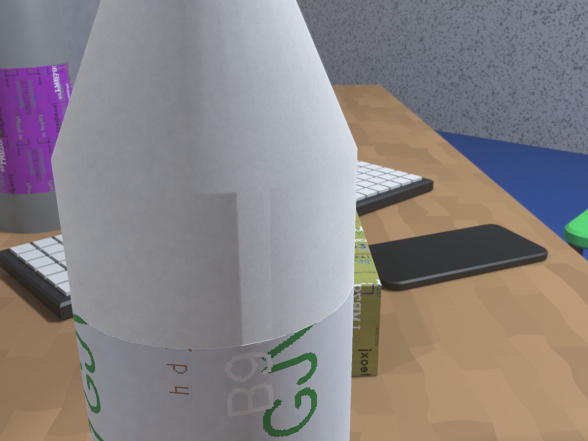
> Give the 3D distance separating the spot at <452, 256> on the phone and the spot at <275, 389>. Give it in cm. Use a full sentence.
Measured in 3D, the distance from the spot at <452, 256> on the phone to the spot at <275, 389> is 41 cm.
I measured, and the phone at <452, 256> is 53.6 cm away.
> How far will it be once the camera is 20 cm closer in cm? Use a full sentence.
That comes to 33.6 cm.
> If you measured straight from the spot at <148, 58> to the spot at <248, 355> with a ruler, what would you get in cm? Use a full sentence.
A string stretched from the spot at <148, 58> to the spot at <248, 355> would measure 6.8 cm.
